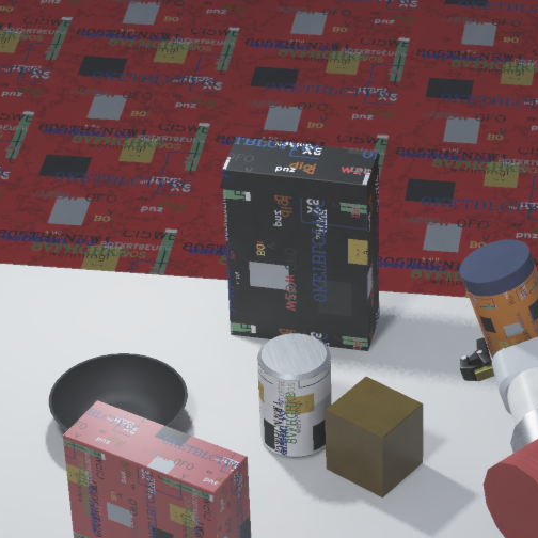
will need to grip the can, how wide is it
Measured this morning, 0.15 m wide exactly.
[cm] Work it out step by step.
Actual size = 15.0 cm, as given
Answer: 15.0 cm
